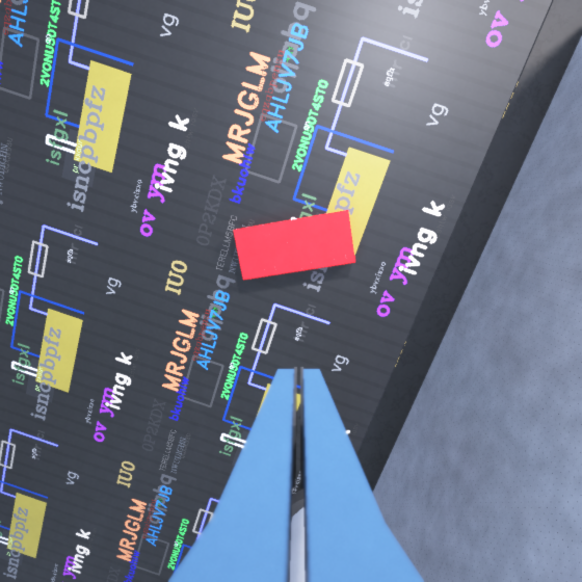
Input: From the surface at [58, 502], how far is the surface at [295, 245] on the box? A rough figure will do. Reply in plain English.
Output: roughly 49 cm
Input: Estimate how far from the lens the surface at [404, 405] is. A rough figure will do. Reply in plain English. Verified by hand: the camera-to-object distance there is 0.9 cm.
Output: About 122 cm, going by the photo. Is 0.9 cm a typo?
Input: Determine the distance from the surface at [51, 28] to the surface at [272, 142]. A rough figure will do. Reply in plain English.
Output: Close to 25 cm.
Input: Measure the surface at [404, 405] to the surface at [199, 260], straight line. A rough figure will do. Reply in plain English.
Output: My estimate is 103 cm.
